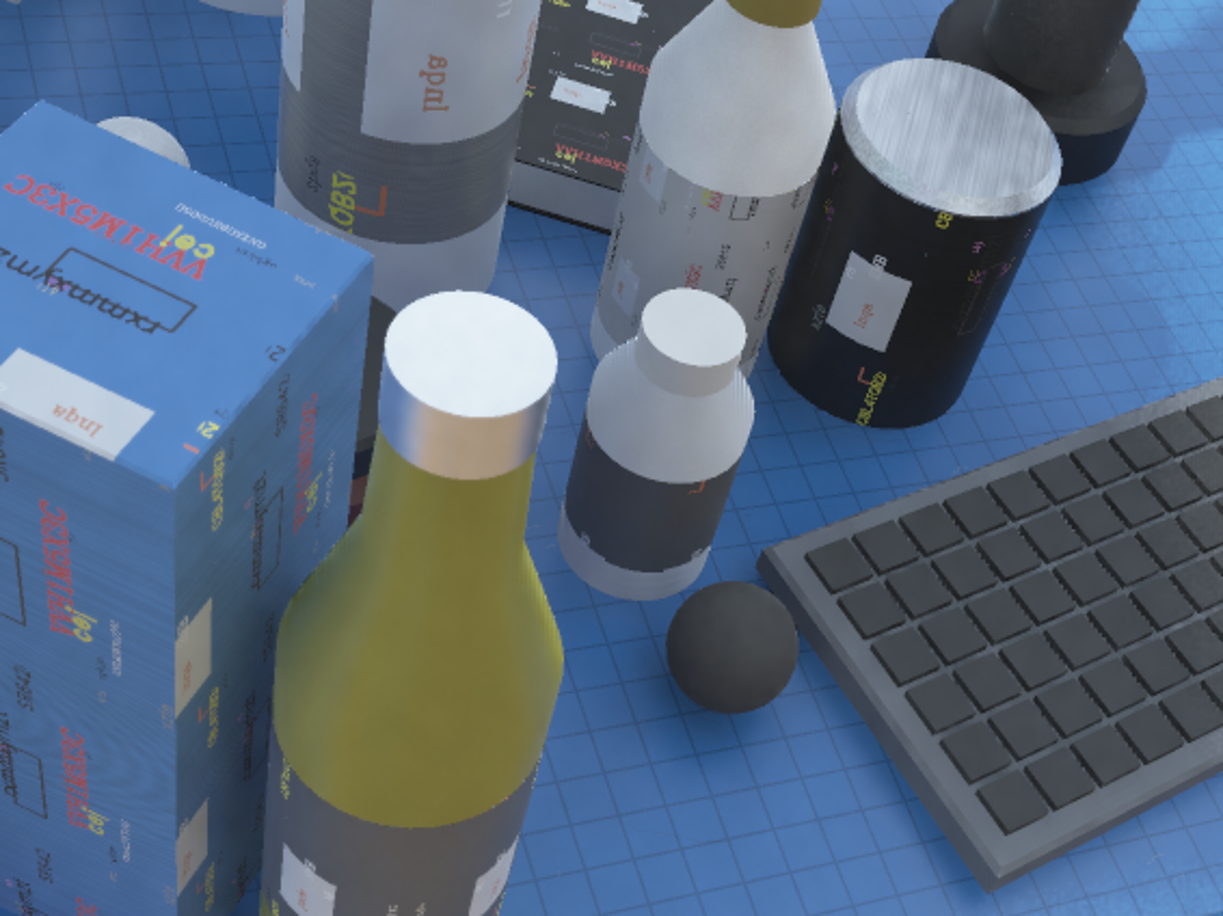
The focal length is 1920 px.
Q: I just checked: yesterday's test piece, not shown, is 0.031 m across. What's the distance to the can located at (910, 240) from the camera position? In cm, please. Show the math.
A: Actual size ≈ 7.0 cm
Edge pixels: (807, 210), (1012, 279)
Apparent size = √((1012 − 807)² + (279 − 210)²) = 216 px
Distance = focal length × actual size ÷ apparent size = 1920 × 7.0 ÷ 216 = 62.2 cm
